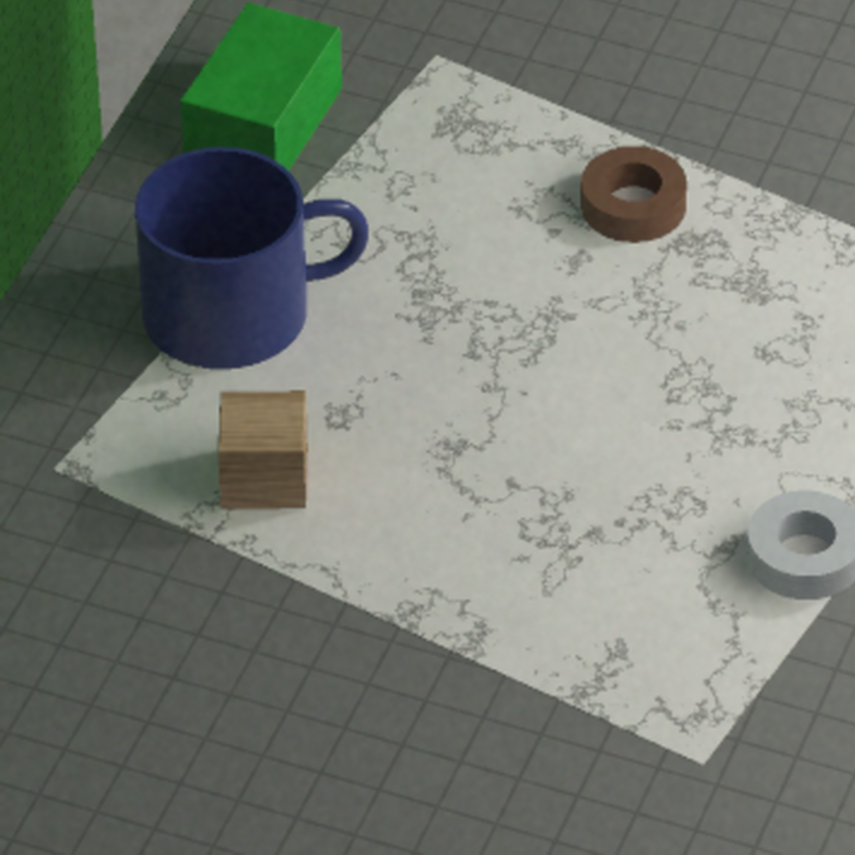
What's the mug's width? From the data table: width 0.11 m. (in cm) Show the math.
True size = 11.0 cm, as given
No estimate is needed, so the answer is 11.0 cm.
